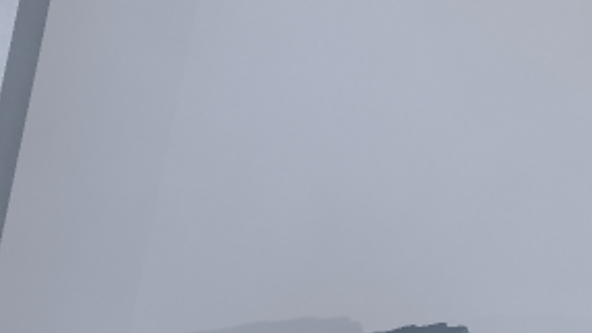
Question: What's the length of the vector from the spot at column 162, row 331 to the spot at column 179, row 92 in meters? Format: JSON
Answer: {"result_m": 0.03}

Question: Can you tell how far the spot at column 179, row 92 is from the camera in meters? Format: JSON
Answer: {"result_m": 0.15}

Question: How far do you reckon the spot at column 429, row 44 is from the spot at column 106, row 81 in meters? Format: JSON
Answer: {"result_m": 0.05}

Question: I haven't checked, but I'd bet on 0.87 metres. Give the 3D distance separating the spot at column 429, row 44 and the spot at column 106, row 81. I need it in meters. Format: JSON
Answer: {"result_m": 0.05}

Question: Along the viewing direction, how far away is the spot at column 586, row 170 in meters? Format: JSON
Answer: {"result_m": 0.16}

